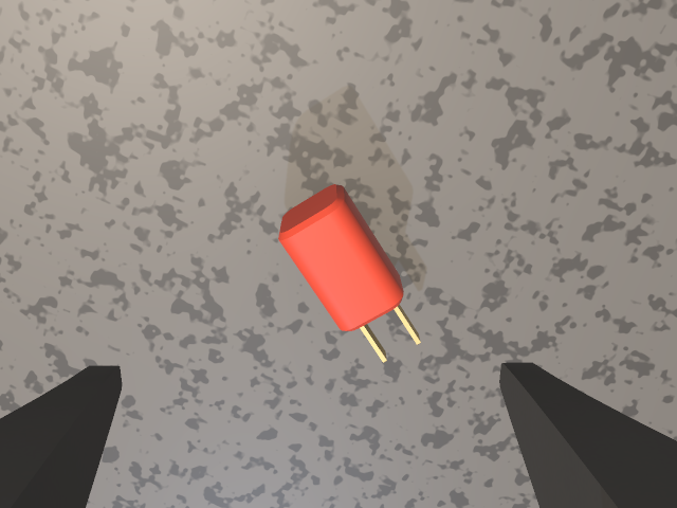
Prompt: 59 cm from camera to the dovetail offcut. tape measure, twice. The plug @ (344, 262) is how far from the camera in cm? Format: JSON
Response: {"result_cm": 21.1}

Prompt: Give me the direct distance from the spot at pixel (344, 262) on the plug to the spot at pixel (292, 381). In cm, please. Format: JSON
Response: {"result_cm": 6.4}

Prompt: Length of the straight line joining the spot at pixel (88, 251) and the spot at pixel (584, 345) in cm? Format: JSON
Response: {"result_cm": 17.4}

